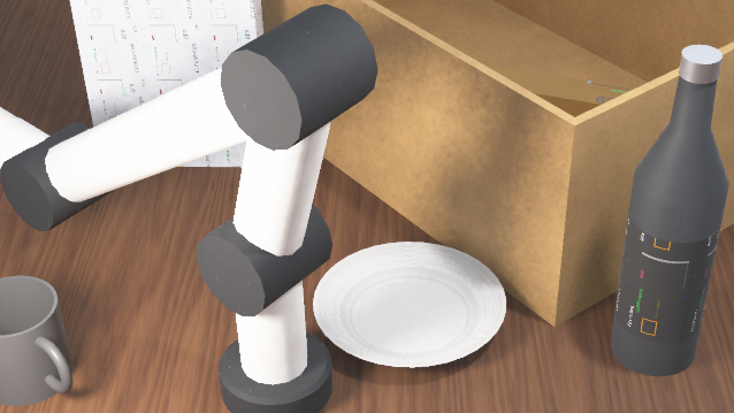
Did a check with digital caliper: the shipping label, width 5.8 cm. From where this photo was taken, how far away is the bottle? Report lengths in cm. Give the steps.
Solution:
Actual span ≈ 7.3 cm
Endpoints: (631, 201), (721, 218)
Span in the image = √((721 - 631)² + (218 - 201)²) = 92 px
Focal length ≈ 1250 px
Distance = focal length · actual span / span in the image = 1250 · 7.3 / 92 = 99.2 cm
